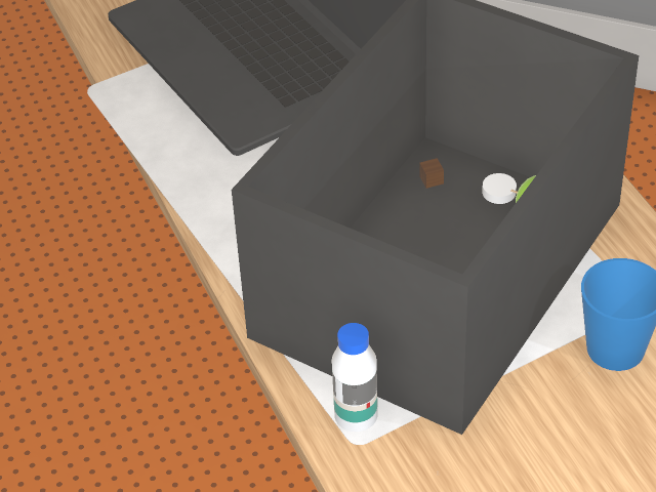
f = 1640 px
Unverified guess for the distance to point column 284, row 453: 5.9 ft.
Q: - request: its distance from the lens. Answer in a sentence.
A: Along the camera's viewing axis, point column 284, row 453 is 7.9 ft out.
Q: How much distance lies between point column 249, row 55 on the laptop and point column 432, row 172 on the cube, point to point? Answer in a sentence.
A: The 3D distance between point column 249, row 55 on the laptop and point column 432, row 172 on the cube comes to 1.1 ft.
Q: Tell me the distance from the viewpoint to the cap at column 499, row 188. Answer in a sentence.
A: The distance from the camera to the cap at column 499, row 188 is 6.1 ft.
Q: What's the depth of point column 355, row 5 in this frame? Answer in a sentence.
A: Point column 355, row 5 has a depth from the camera of 6.7 ft.
